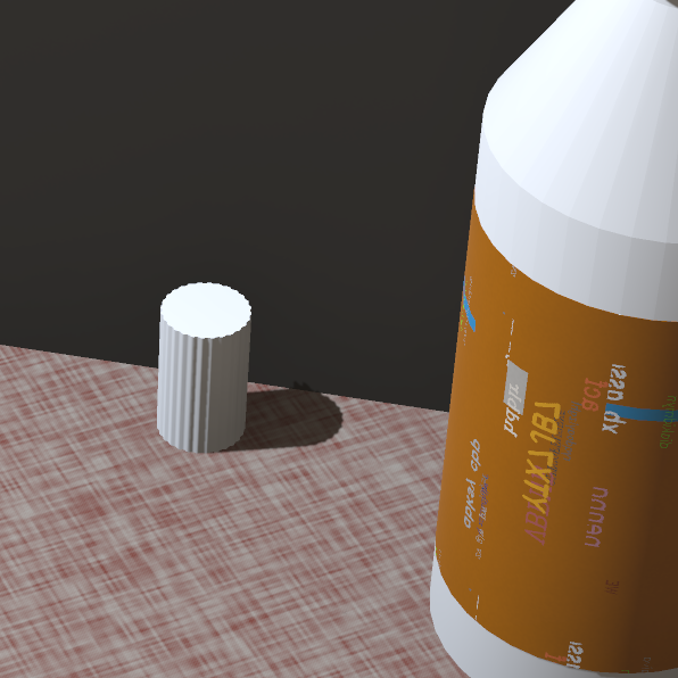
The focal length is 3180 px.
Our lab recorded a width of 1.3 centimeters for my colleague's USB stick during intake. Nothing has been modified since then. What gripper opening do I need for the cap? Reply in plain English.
Looks like 1.9 centimeters.

